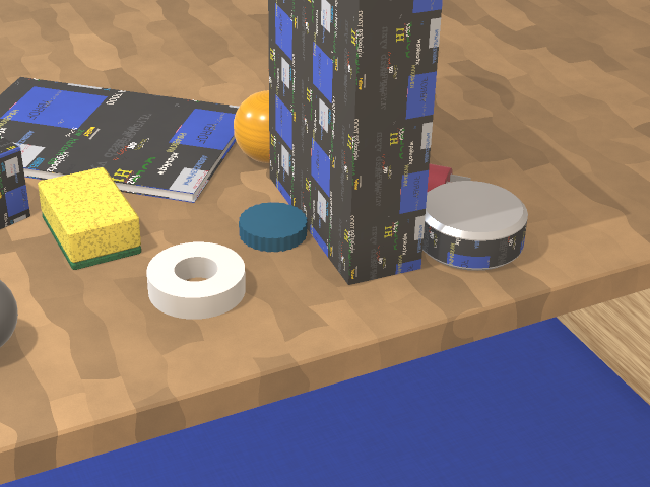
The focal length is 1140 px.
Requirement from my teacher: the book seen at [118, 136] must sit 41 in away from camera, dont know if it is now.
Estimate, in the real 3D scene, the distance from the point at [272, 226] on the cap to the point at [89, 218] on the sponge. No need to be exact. roughly 6 in
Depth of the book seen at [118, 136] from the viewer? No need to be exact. roughly 40 in
